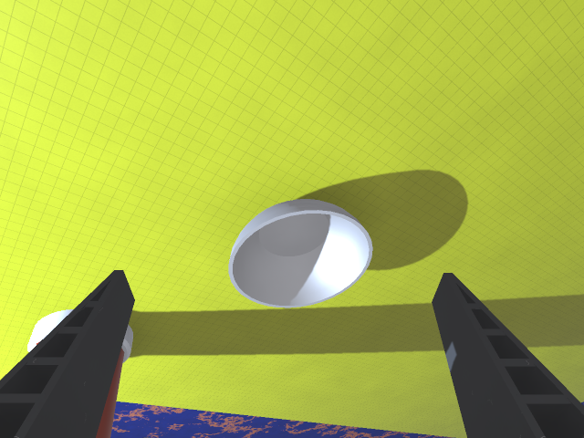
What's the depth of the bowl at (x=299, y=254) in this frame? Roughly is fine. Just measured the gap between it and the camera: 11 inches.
11 inches
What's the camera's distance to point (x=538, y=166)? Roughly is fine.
roughly 10 inches
